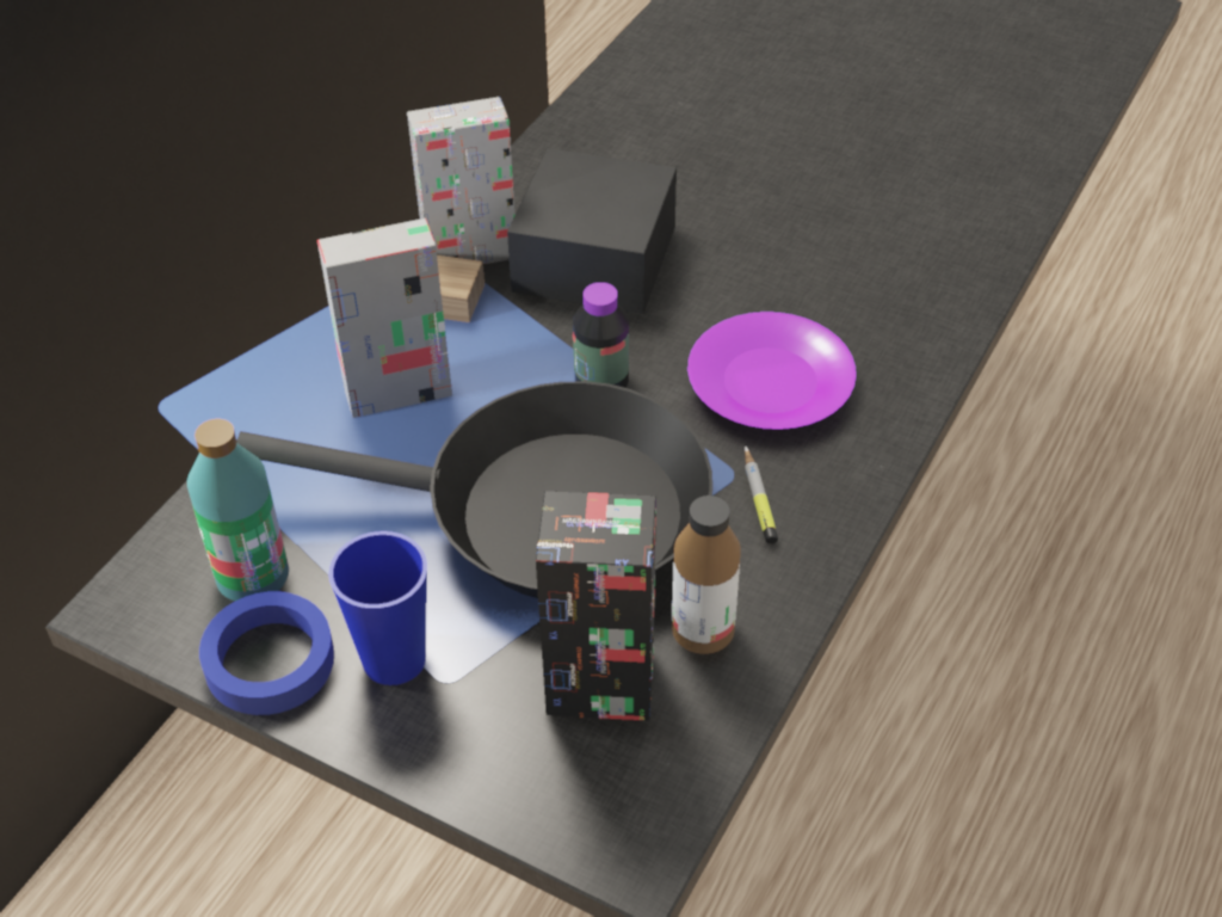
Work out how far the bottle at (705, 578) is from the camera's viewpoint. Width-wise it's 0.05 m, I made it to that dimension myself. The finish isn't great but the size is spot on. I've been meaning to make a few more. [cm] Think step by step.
Actual span = 5.0 cm, as given
Edges: (673, 573), (737, 576)
Span in pixels = √((737 - 673)² + (576 - 573)²) = 64 px
Focal length ≈ 1630 px
Depth = focal length · actual span / span in pixels = 1630 · 5.0 / 64 = 127.3 cm
